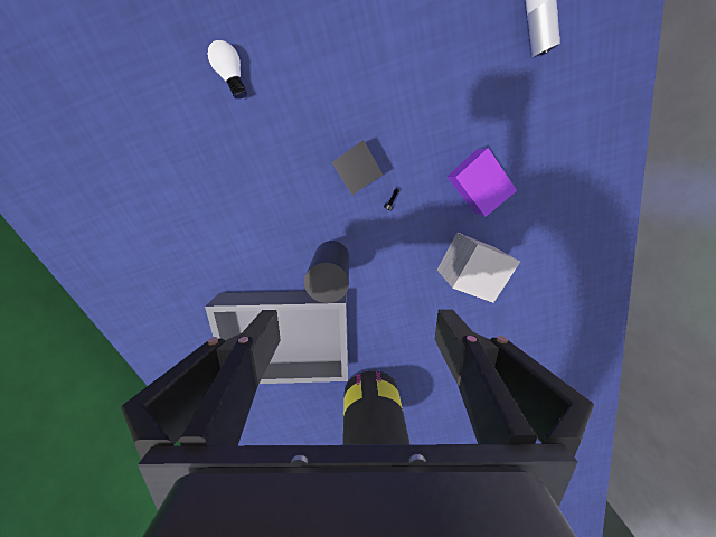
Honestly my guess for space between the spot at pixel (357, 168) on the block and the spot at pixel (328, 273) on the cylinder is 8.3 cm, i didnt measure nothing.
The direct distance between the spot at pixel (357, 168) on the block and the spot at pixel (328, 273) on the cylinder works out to 9.2 cm.
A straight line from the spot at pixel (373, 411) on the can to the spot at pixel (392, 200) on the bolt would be 22.6 cm long.
